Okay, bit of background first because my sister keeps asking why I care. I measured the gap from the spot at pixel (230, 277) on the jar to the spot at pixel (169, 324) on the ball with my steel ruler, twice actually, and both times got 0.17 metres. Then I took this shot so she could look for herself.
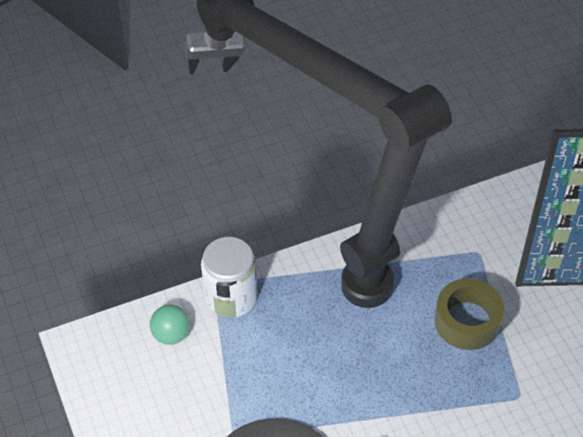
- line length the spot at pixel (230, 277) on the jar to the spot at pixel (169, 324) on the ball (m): 0.17
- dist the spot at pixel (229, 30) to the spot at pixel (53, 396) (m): 1.48
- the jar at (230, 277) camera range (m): 2.74
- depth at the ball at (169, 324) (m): 2.77
